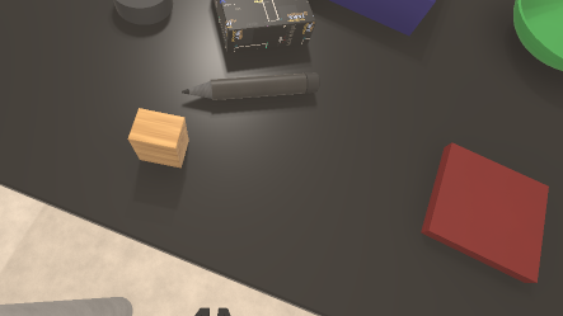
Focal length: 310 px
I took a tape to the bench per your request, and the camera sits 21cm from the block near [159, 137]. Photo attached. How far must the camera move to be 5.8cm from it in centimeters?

15.2cm

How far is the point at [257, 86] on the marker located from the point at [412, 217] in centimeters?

16.9cm

